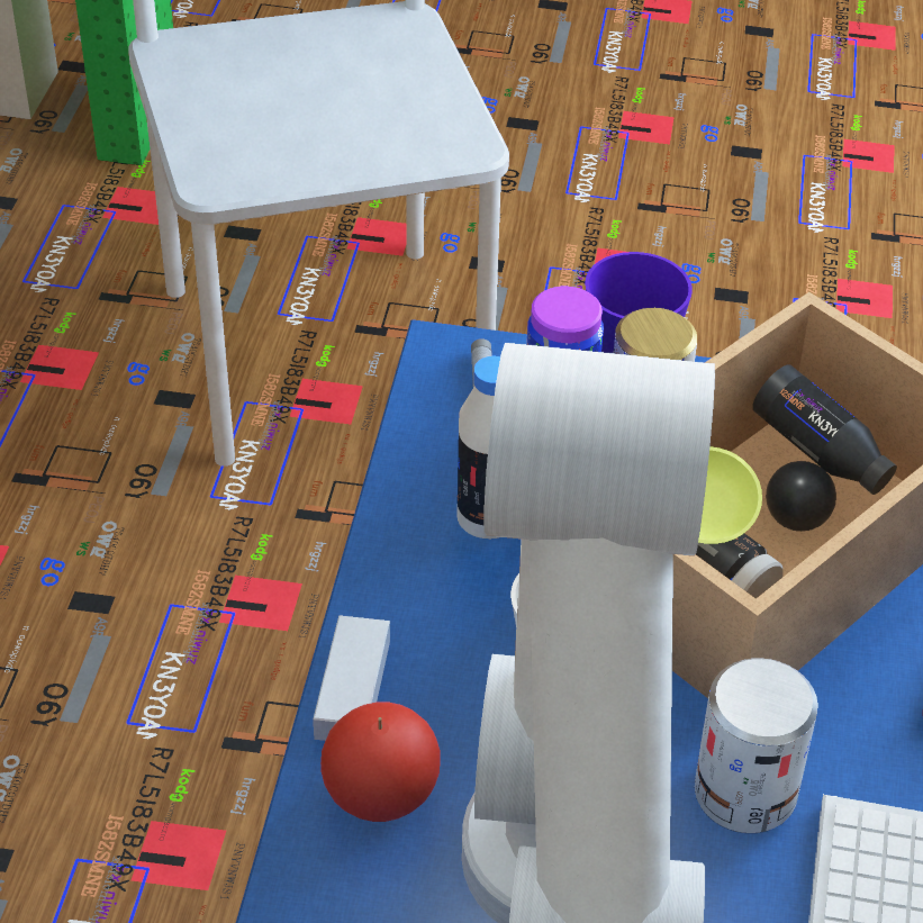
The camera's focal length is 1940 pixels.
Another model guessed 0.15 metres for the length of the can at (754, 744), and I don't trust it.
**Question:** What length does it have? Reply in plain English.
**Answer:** It comes to about 0.13 metres.

